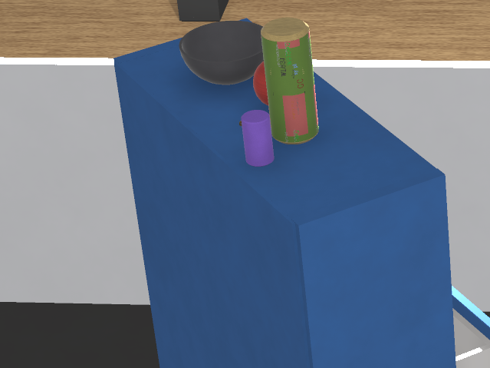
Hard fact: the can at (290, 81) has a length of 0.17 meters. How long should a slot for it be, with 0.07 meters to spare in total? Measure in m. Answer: 0.24 meters.
